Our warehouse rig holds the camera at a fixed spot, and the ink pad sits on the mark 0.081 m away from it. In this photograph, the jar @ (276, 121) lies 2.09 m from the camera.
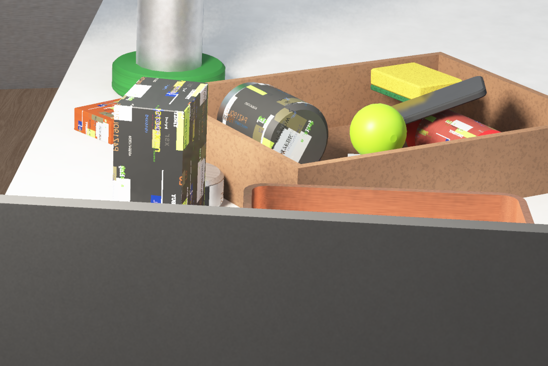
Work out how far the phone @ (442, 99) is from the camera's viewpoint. 2.16 m
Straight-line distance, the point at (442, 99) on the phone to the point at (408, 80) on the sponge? 0.08 m
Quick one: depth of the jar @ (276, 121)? 2.09 m
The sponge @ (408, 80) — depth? 2.23 m
